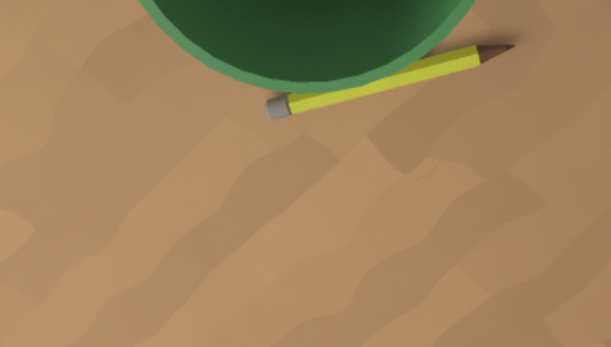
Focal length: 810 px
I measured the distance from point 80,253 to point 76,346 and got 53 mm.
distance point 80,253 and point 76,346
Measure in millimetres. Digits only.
53

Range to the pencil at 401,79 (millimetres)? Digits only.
296

